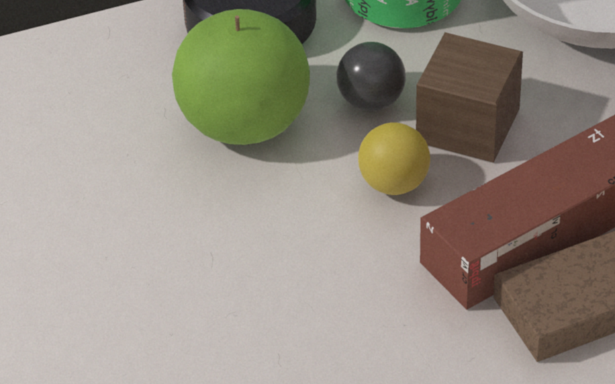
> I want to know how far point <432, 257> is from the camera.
About 121.4 cm.
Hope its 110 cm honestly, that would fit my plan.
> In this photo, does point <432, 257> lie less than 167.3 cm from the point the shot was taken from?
Yes.
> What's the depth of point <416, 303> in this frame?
About 121.1 cm.
